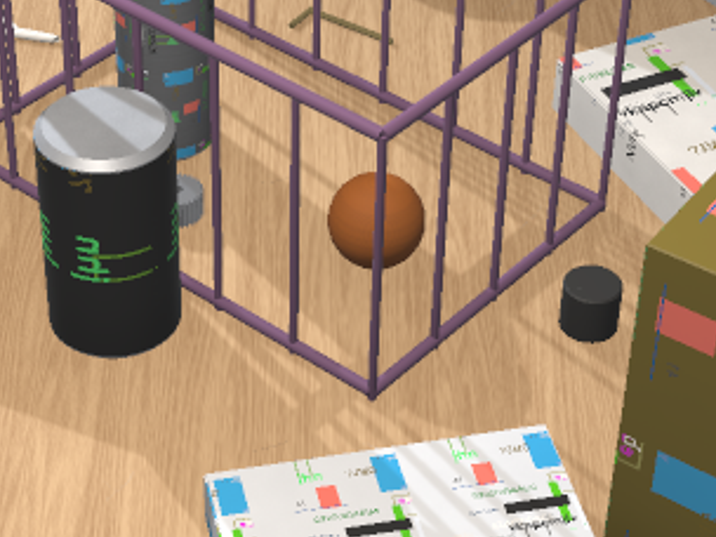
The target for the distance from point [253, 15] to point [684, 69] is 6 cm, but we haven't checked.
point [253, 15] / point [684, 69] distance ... 25 cm
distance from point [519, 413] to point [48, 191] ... 25 cm
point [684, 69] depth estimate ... 117 cm
